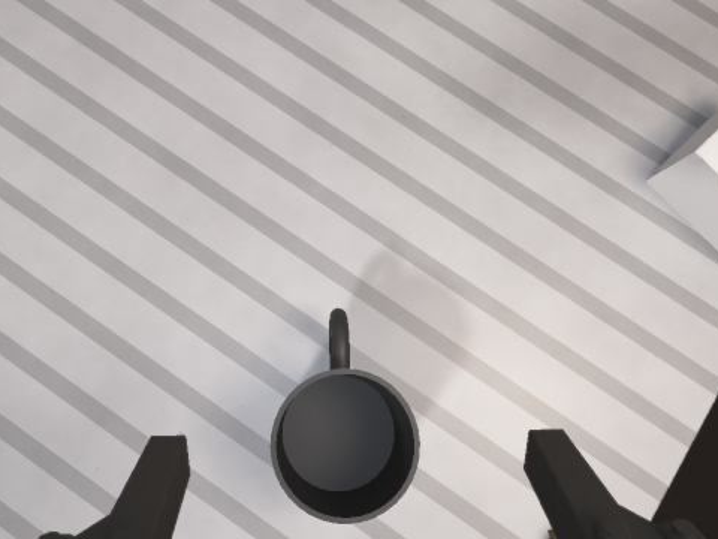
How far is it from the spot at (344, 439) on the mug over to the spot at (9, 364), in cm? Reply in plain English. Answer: In the real scene, the spot at (344, 439) on the mug and the spot at (9, 364) are separated by 22.5 cm, point to point.
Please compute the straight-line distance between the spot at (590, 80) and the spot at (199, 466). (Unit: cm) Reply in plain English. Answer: The vector from the spot at (590, 80) to the spot at (199, 466) has a length of 39.1 cm.
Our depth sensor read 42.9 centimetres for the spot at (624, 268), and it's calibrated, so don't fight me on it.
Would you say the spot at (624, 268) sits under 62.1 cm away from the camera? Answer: yes
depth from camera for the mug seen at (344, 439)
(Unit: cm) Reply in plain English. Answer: Relative to the camera, the mug seen at (344, 439) sits at a depth of 38.8 cm.
